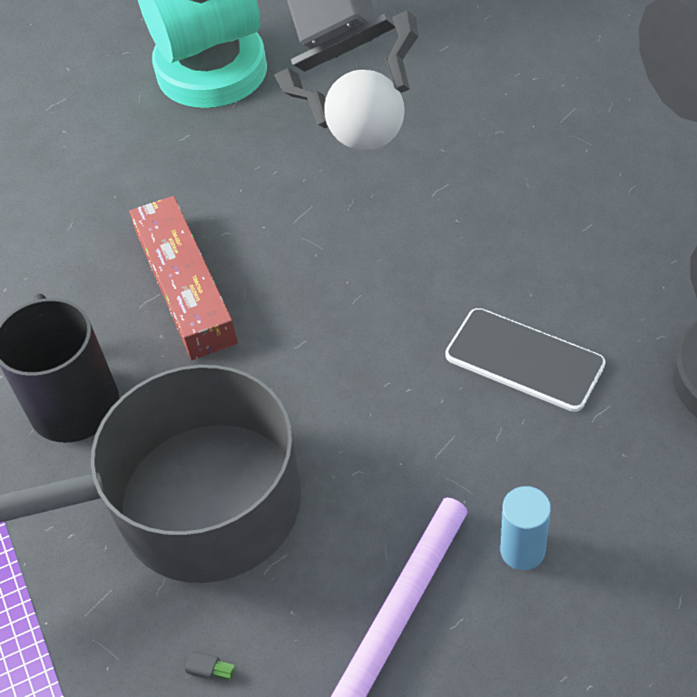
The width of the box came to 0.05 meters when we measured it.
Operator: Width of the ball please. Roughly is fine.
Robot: About 0.06 meters
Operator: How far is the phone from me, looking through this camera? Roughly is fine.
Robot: About 1.14 meters
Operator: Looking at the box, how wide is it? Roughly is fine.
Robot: 0.05 meters
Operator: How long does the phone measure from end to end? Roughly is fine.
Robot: About 0.14 meters
